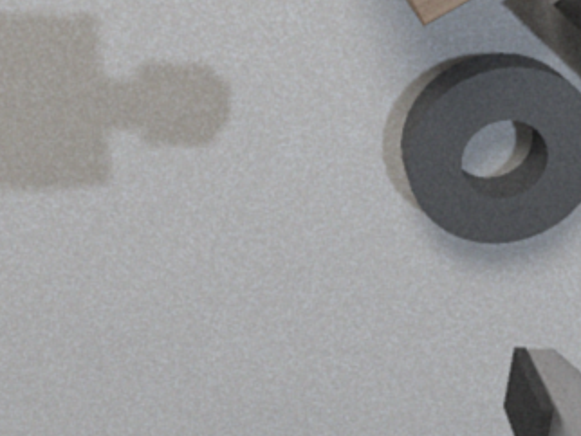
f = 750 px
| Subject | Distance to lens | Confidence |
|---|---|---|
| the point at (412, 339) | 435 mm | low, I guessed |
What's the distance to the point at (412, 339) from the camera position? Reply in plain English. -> The point at (412, 339) sits 342 mm from the camera.
